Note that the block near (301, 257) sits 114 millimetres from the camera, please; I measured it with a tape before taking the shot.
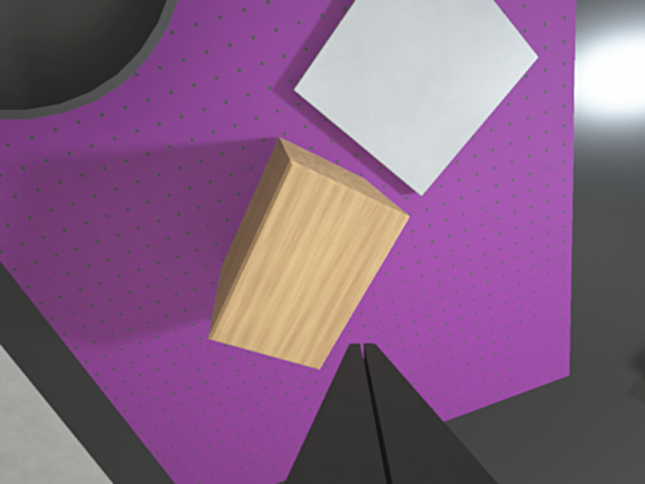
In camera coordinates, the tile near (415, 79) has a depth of 148 millimetres.
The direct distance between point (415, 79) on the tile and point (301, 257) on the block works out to 92 millimetres.
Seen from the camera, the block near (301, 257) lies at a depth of 114 millimetres.
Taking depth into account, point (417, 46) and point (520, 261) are 130 millimetres apart.
